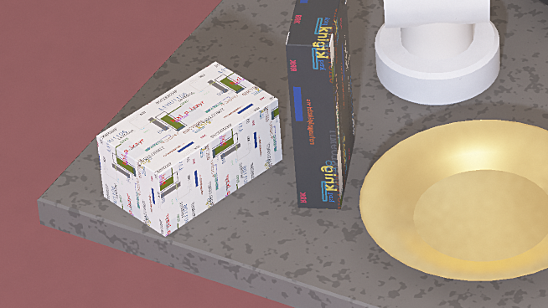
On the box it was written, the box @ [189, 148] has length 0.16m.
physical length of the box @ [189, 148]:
0.16m
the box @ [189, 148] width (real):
0.1m
